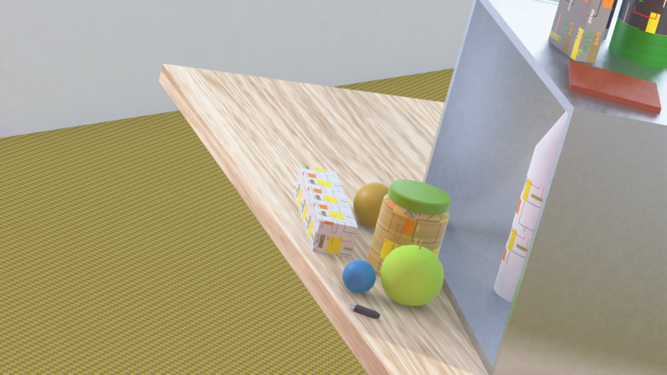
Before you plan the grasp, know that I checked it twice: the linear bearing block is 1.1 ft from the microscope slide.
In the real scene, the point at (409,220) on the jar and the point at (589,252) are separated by 1 ft, point to point.
